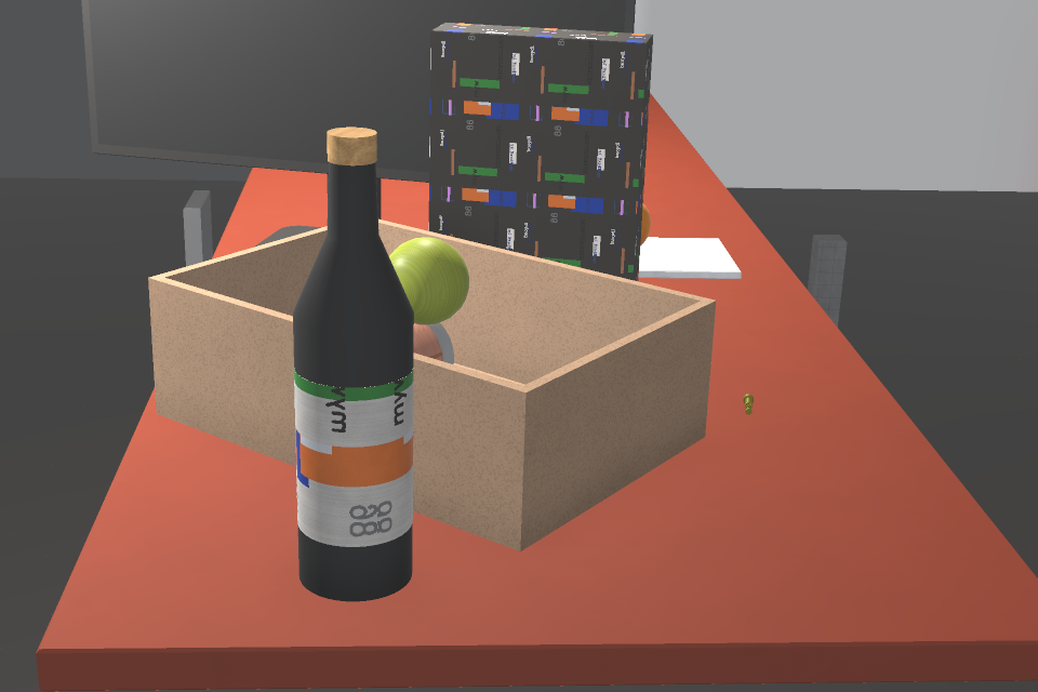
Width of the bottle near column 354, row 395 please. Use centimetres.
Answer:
7.4
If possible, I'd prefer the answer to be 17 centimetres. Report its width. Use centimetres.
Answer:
7.4
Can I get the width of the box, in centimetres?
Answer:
19.4
